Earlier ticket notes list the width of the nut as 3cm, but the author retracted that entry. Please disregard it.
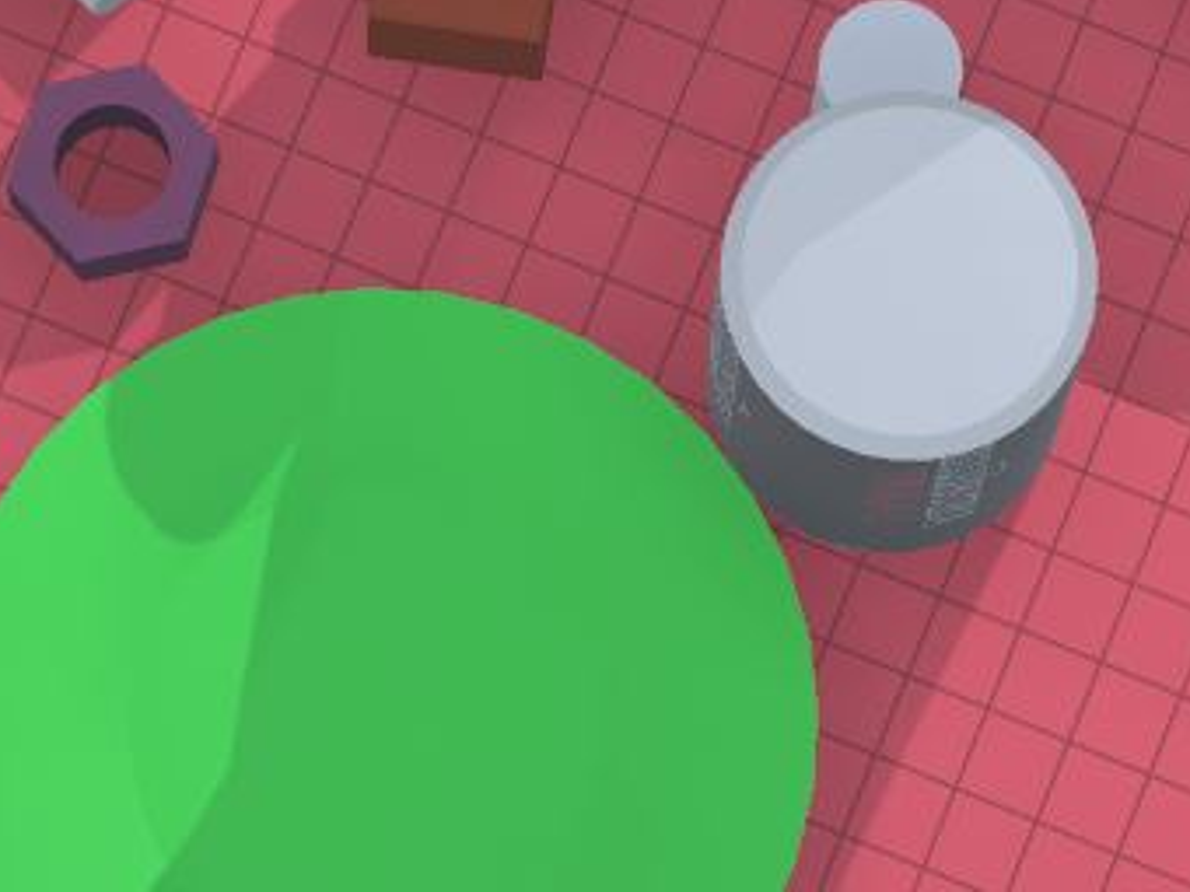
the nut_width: 4cm.
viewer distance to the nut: 188cm.
